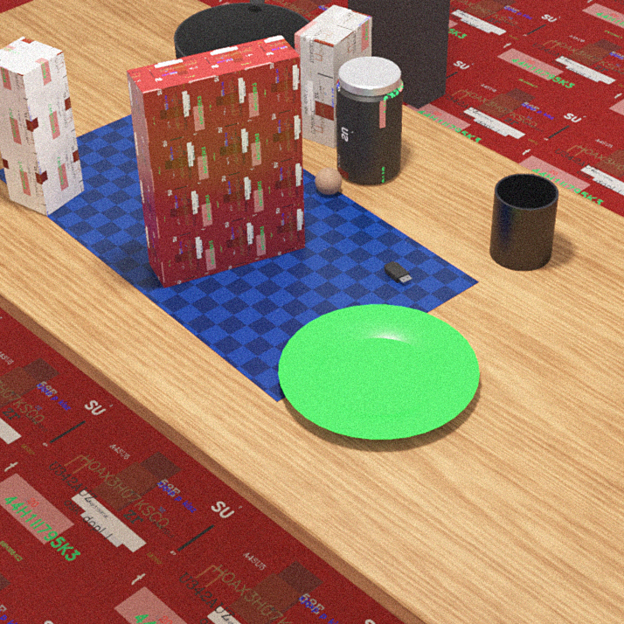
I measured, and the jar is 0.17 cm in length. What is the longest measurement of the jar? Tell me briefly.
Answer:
That 0.17 cm doesn't fit this picture. I'd estimate 0.17 m.
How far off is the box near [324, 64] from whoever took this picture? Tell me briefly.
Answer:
Somewhere near 1.86 m.
